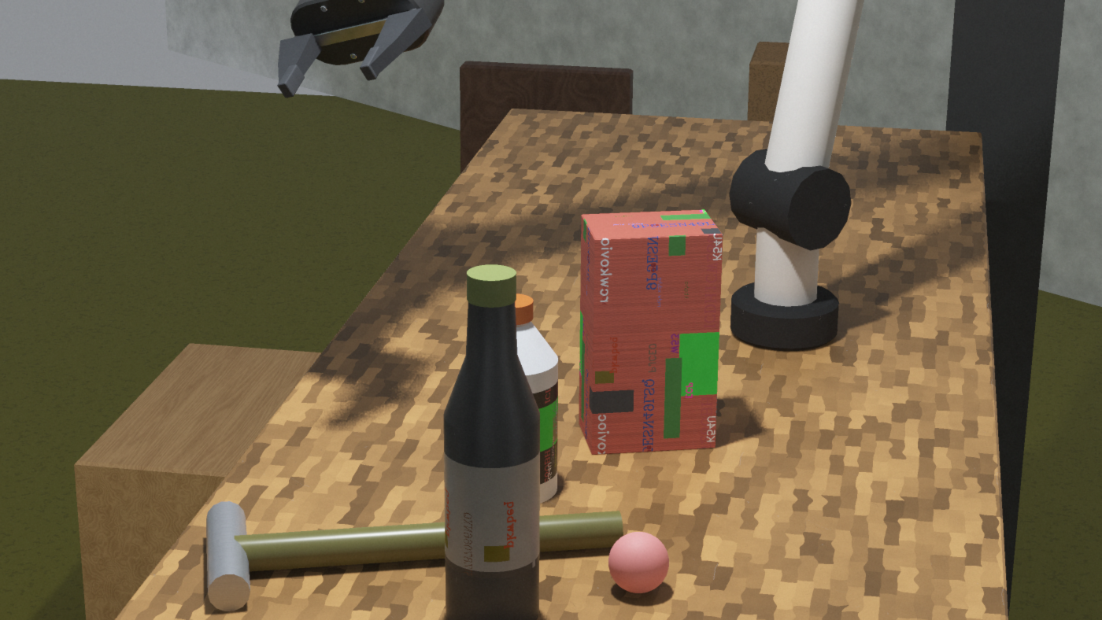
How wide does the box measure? 10 cm
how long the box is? 18 cm
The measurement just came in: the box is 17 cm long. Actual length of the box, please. 17 cm
